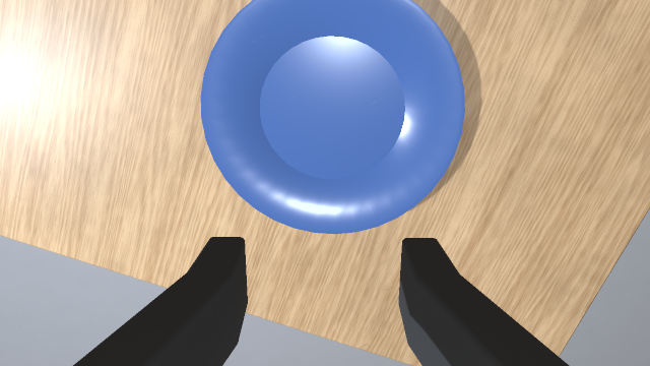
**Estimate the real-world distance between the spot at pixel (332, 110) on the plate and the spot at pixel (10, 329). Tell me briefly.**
Roughly 1515 mm.

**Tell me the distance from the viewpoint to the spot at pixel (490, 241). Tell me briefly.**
Close to 423 mm.

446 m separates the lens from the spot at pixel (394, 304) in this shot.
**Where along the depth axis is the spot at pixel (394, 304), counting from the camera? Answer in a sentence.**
I think there's been a mix-up: it looks like 446 mm, not 446 m.

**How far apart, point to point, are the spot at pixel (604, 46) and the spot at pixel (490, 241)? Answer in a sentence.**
That's roughly 158 mm.

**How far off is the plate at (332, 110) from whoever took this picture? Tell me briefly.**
Approximately 388 mm.

